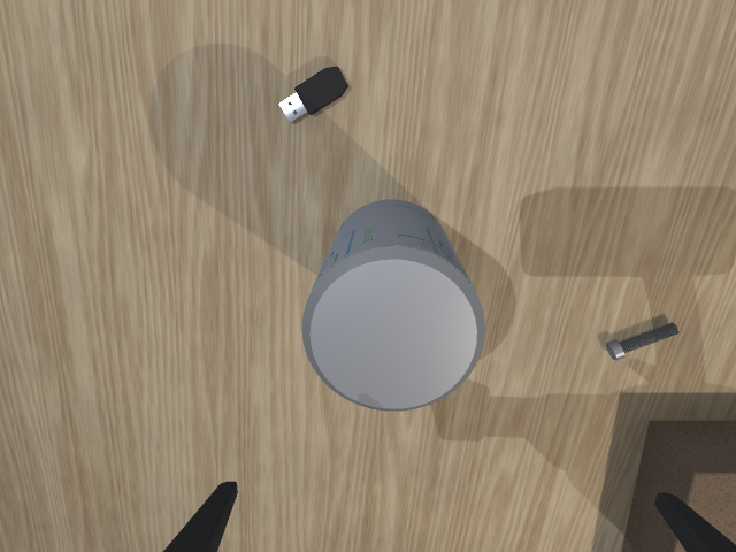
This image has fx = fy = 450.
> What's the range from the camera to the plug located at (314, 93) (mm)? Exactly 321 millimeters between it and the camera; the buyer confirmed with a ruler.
321 millimeters.
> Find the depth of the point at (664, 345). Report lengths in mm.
388 millimeters.
